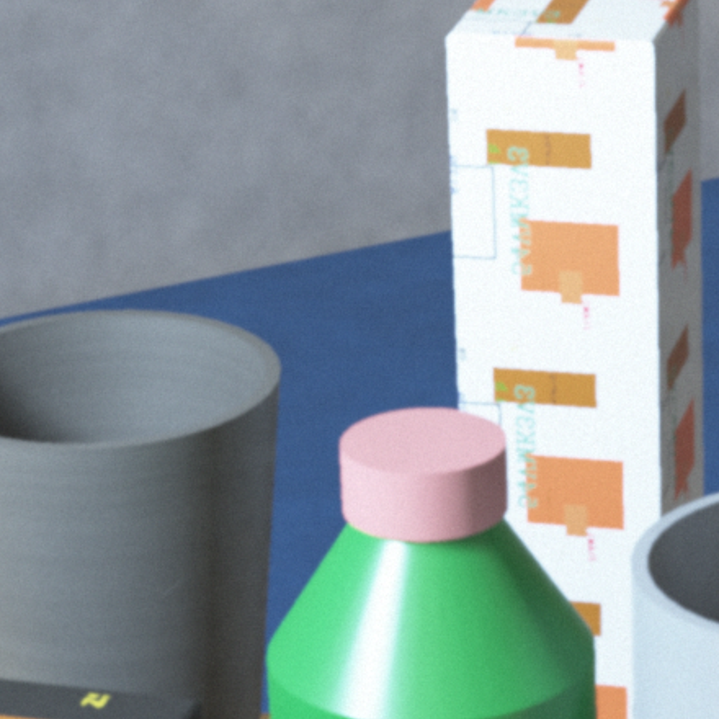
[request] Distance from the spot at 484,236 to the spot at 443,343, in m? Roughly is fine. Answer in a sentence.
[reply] The distance is about 2.61 m.
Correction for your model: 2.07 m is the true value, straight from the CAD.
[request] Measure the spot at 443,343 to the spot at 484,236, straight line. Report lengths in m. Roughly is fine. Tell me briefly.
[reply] 2.07 m
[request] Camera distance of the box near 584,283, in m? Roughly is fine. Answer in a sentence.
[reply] It's 0.68 m away.
